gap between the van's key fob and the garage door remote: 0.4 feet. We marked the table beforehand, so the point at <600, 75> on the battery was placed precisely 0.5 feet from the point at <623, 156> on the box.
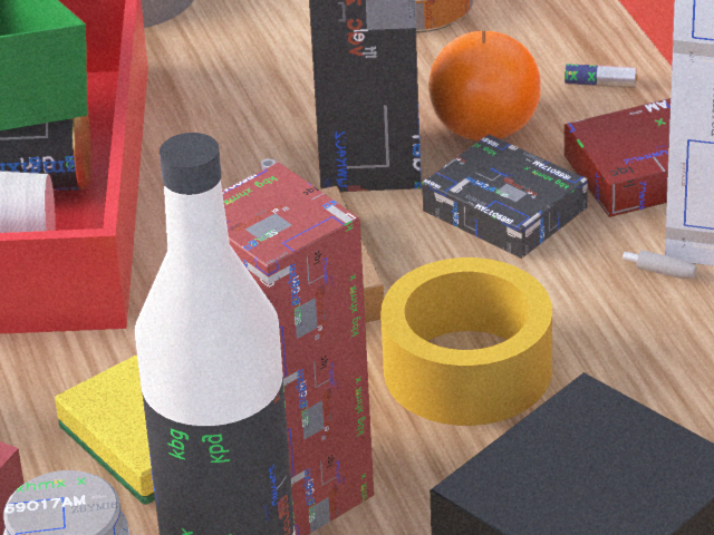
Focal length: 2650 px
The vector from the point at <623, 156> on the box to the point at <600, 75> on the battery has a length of 0.5 feet.
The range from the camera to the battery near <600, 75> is 7.6 feet.
